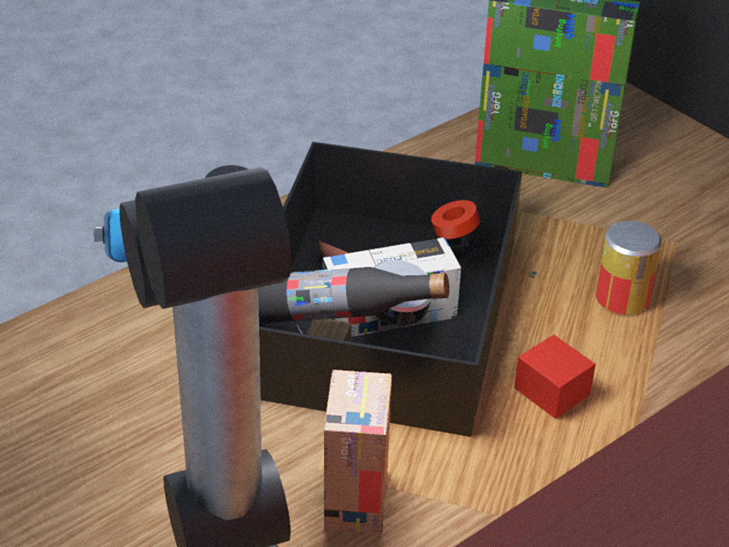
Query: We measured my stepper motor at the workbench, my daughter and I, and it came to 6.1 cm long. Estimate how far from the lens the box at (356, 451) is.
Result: The camera is 142.4 cm from the box at (356, 451).
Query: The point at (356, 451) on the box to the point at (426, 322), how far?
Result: Approximately 38.6 cm.
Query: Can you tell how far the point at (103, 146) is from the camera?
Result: About 344.5 cm.
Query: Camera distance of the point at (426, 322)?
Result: Looks like 177.7 cm.
